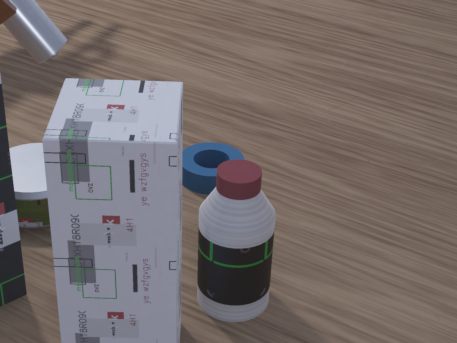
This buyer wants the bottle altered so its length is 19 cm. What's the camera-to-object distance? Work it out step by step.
True size ≈ 11.6 cm
Edges: (232, 321), (239, 159)
Apparent size = sqrt((239 - 232)^2 + (321 - 159)^2) = 162 px
Focal length ≈ 830 px
Distance = focal length * true size / apparent size = 830 * 11.6 / 162 = 59.4 cm
